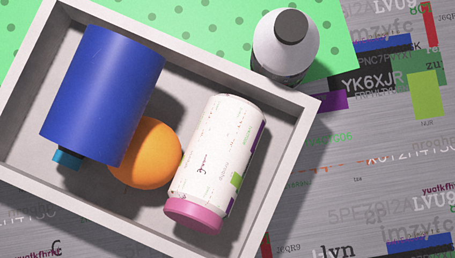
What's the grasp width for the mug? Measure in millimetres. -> Roughly 78 mm.
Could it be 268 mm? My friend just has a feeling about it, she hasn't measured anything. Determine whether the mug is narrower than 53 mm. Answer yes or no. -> No.
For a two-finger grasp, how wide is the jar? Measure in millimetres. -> Roughly 65 mm.
